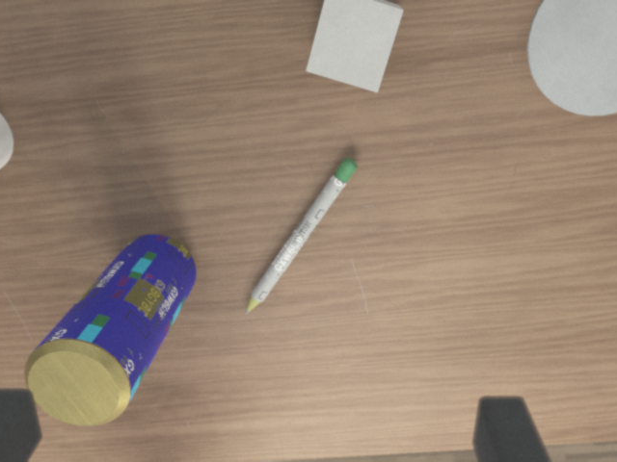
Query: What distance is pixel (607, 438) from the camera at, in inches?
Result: about 17.6 inches
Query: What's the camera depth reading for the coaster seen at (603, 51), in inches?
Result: about 13.2 inches
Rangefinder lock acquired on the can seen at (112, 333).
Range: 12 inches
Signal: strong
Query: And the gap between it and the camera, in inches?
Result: 12 inches
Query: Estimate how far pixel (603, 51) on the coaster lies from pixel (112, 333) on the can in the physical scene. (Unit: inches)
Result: about 12.2 inches
